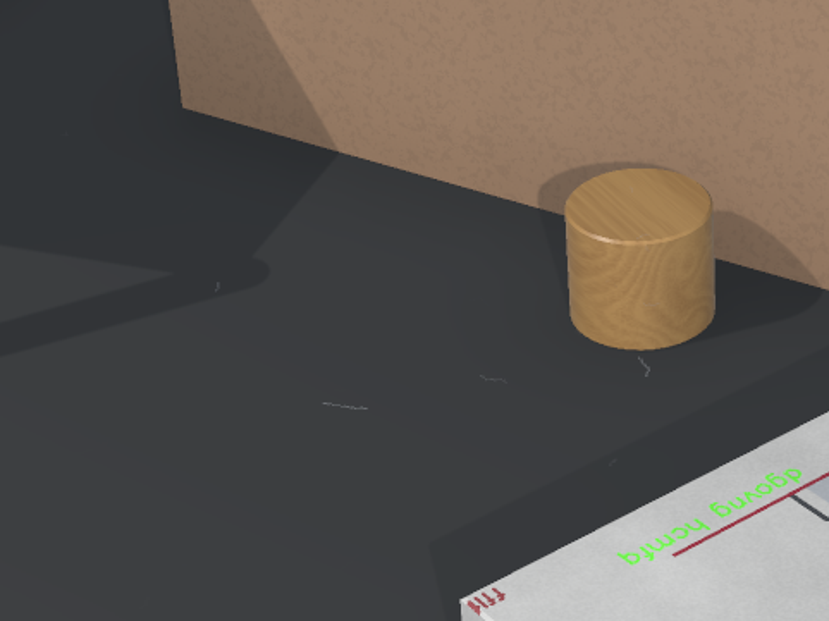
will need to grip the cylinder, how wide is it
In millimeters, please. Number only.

37

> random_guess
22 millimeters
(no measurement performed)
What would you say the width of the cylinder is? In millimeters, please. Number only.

37

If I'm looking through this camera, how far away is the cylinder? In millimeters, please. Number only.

731

